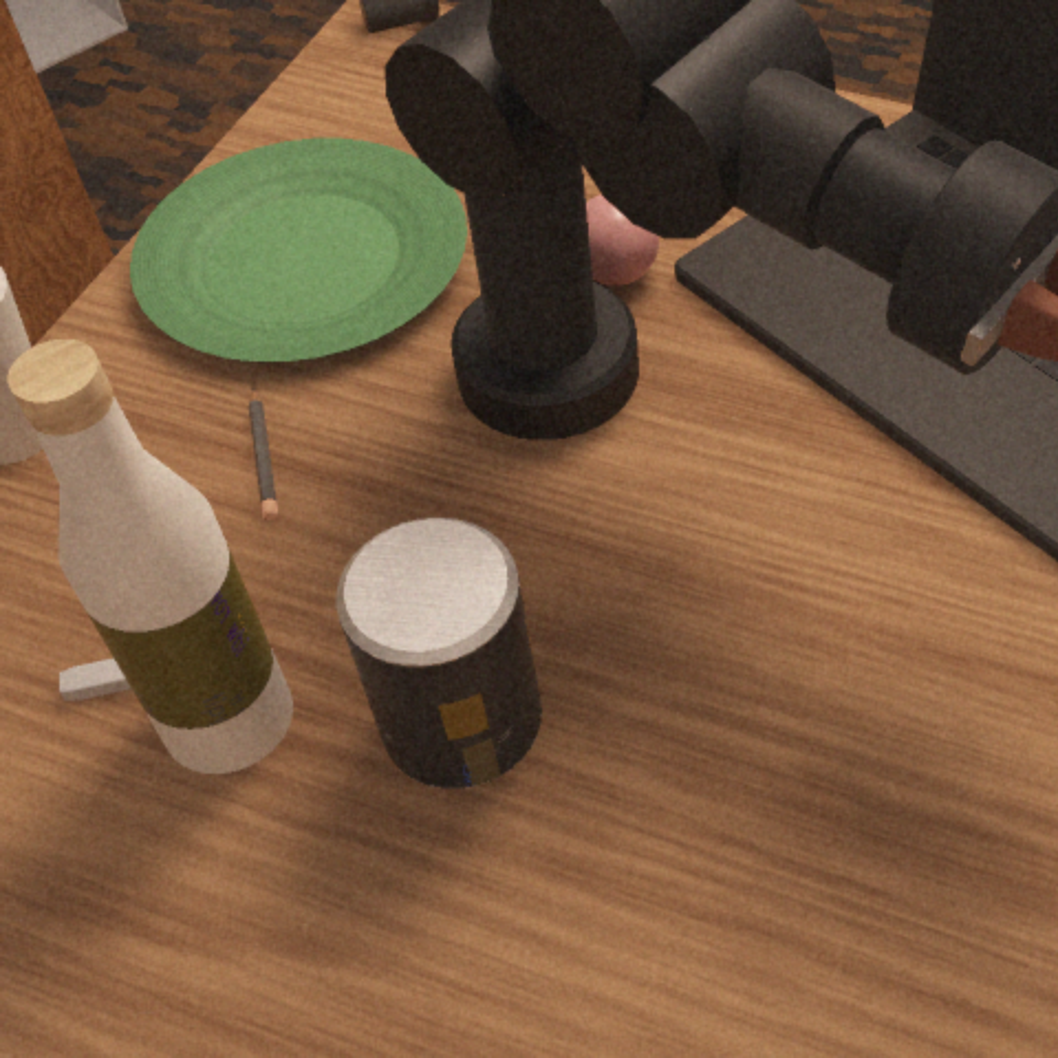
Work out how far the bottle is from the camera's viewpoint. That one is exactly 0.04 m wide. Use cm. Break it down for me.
True size ≈ 4.0 cm (as stated)
Edge pixels: (78, 593), (213, 514)
Apparent size = √((213 − 78)² + (593 − 514)²) = 156 px
Focal length ≈ 1490 px
Distance from the camera = focal length × true size / apparent size = 1490 × 4.0 / 156 = 38.2 cm
